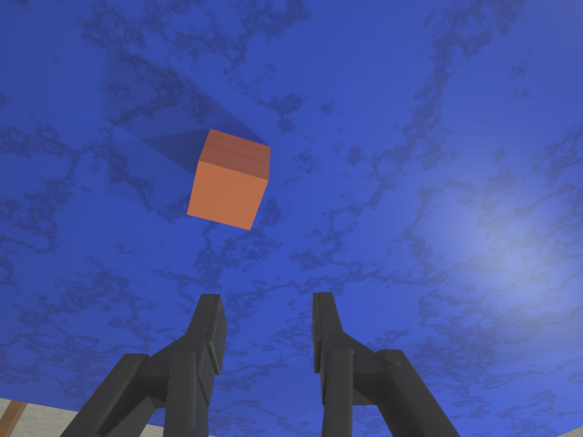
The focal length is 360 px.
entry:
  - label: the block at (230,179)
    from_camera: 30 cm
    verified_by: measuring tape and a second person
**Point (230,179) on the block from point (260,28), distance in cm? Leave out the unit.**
12

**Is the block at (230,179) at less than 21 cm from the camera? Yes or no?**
no

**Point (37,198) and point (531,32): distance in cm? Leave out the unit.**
49

